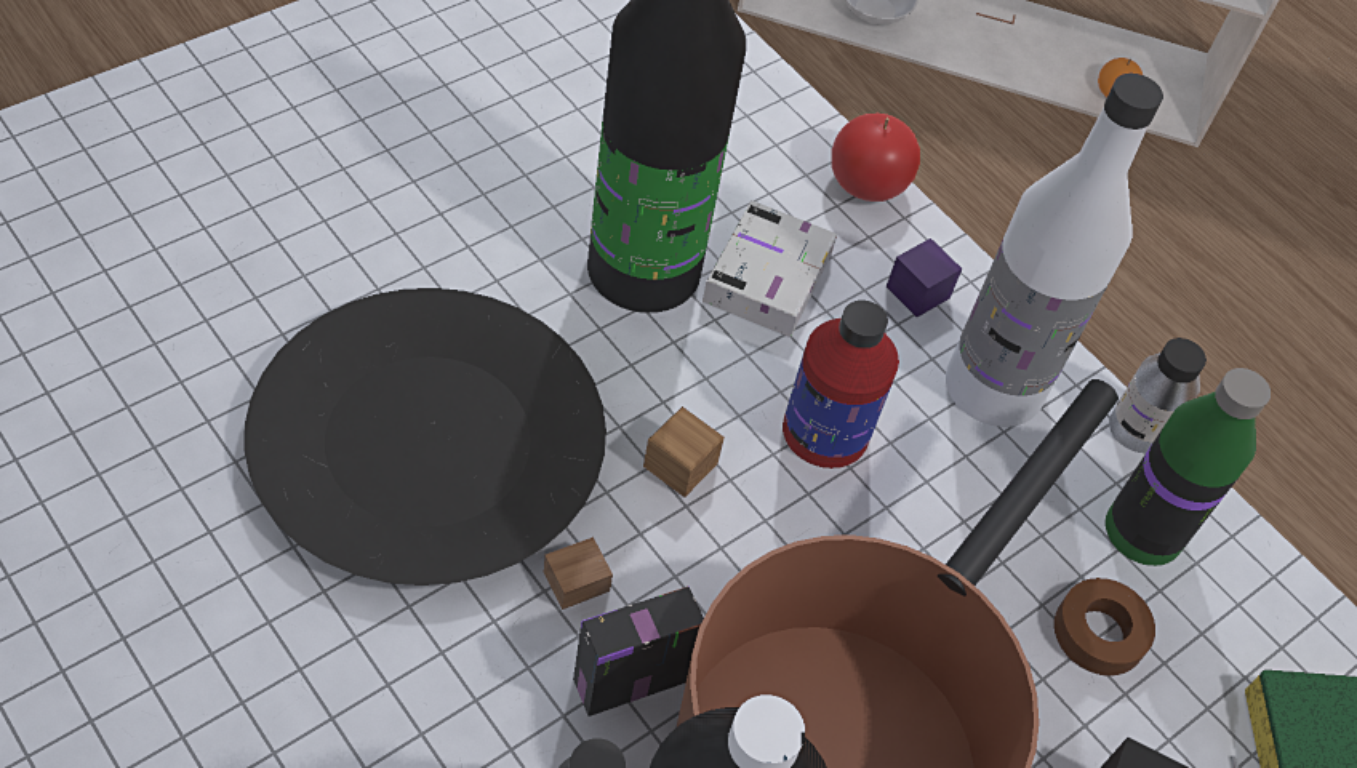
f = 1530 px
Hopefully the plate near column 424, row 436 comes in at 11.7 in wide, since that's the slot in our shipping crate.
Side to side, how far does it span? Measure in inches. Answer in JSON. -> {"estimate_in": 9.5}
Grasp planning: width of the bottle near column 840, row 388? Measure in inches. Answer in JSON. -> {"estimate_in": 2.4}
